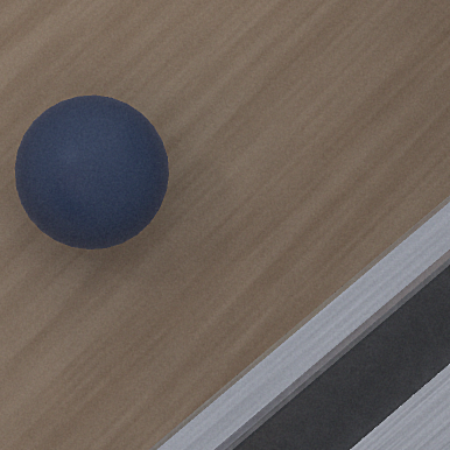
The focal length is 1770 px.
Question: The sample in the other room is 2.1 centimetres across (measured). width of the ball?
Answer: 4.2 centimetres wide.

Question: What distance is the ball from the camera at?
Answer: Looks like 47 centimetres.

